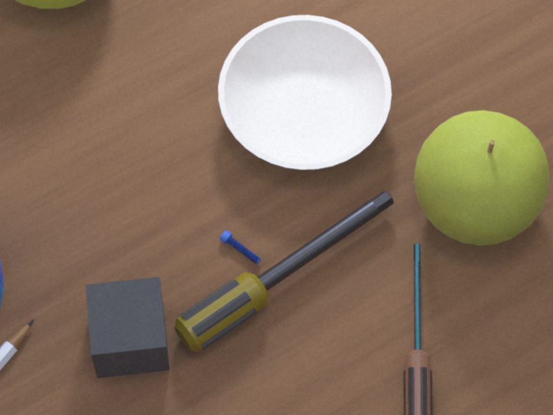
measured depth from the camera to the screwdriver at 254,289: 33.6 inches
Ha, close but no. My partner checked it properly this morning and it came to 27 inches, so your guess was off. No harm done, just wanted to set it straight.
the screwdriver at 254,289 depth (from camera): 27 inches
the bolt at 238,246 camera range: 27.8 inches
